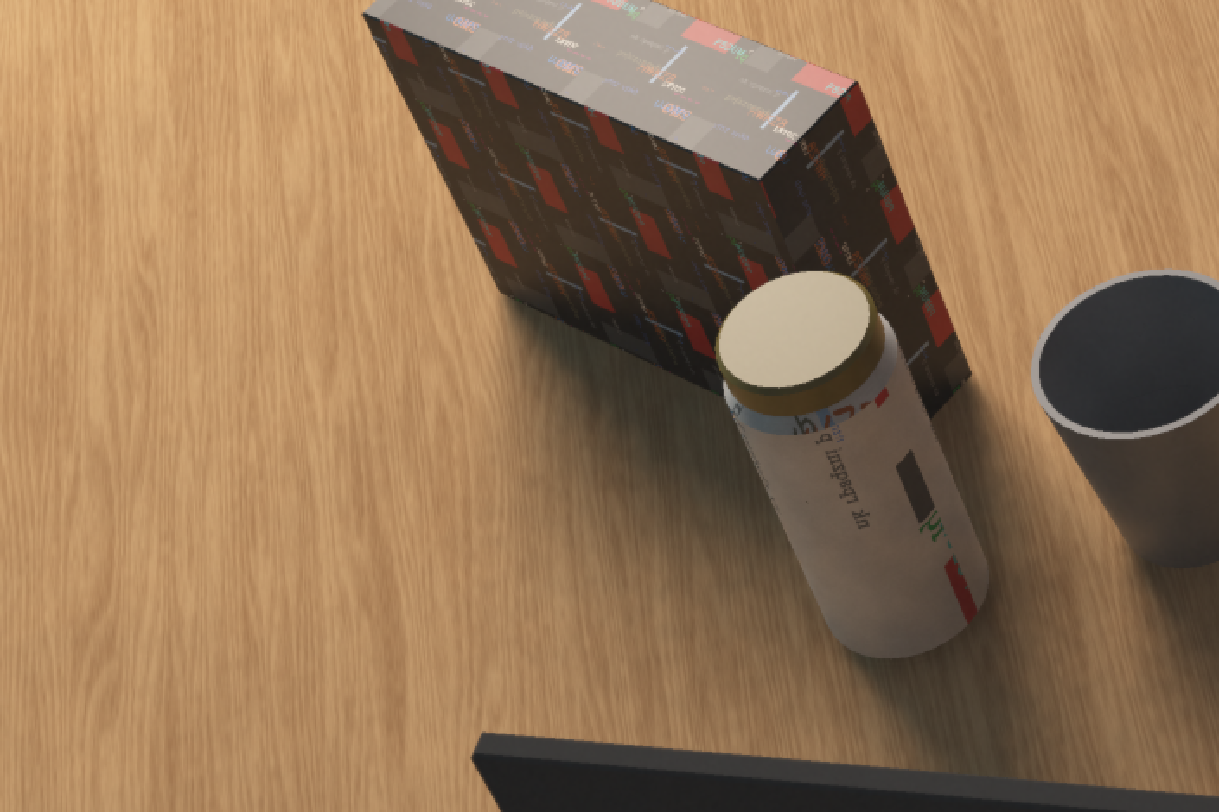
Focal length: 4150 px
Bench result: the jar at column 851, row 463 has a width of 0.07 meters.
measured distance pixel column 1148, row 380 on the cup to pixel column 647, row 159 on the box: 0.23 meters
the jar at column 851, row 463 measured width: 0.07 meters
